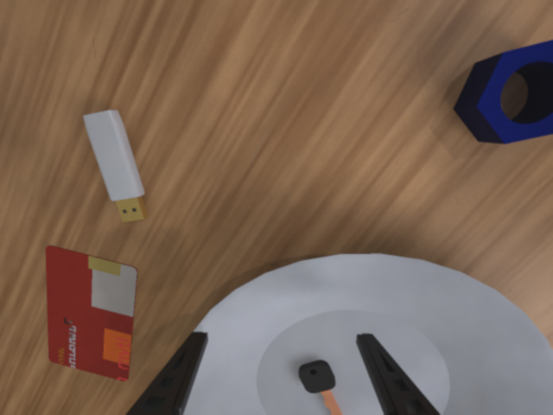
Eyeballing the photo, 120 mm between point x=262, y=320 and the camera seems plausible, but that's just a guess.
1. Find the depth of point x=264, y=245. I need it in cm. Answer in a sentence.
The depth is 14.3 centimeters.
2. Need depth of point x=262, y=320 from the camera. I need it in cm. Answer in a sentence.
It's about 14.4 centimeters away.
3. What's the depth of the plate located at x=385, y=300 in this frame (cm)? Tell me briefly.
13.6 centimeters.
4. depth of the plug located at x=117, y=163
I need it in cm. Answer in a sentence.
That's 13.1 centimeters.
